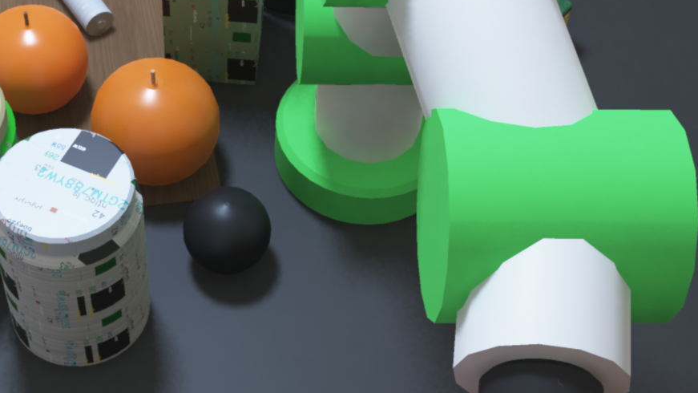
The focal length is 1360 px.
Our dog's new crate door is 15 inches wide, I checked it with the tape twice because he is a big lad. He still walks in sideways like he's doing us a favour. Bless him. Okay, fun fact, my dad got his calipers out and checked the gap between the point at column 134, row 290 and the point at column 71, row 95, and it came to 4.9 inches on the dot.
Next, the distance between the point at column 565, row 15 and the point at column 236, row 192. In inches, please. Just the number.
7.6
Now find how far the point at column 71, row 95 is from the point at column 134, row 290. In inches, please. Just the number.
4.9
